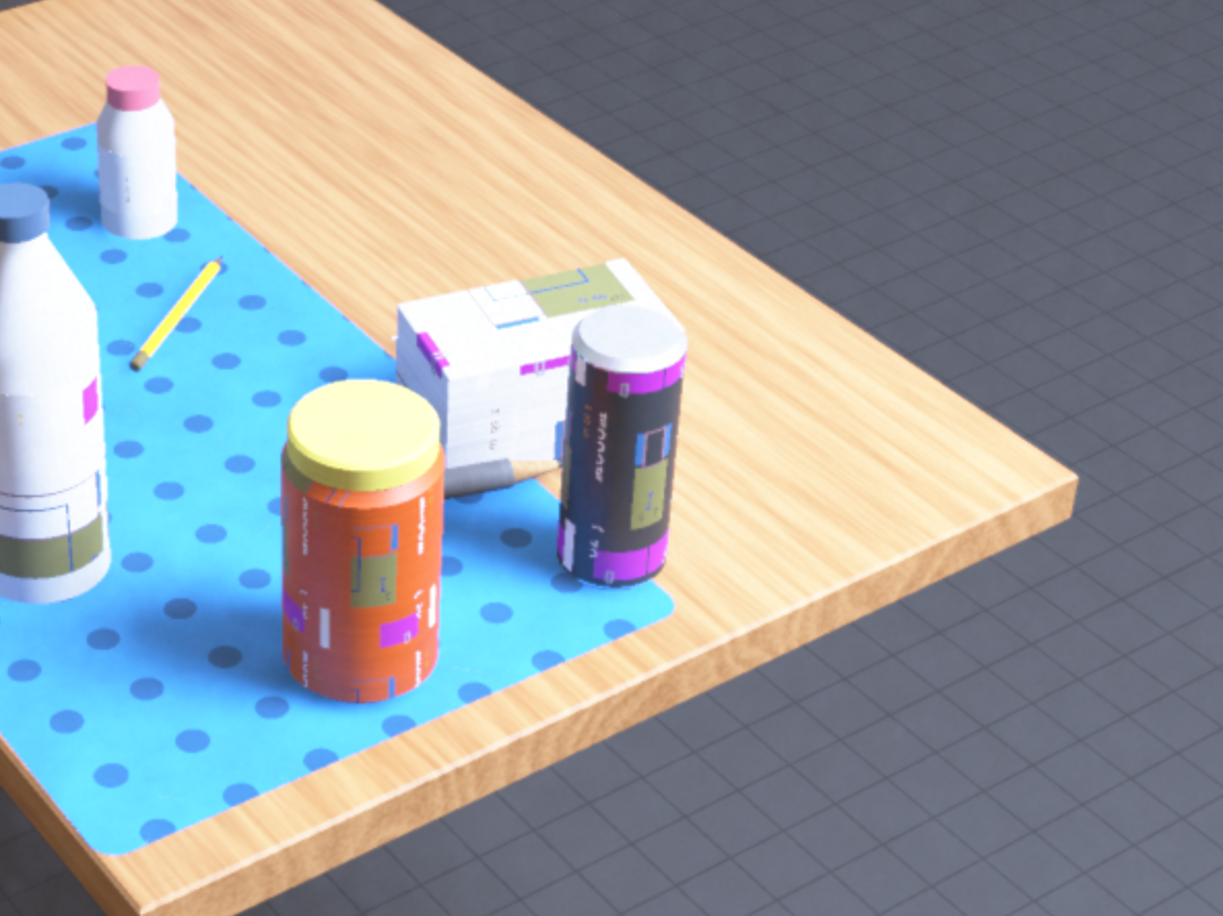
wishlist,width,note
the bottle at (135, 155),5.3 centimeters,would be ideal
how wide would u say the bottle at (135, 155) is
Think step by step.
Depth ≈ 152.6 cm
Opposite edges: (97, 153), (174, 151)
Apparent size = sqrt((174 - 97)^2 + (153 - 151)^2) = 77 px
Focal length ≈ 2700 px
Actual size = depth * apparent size / focal length = 152.6 * 77 / 2700 = 4.4 cm
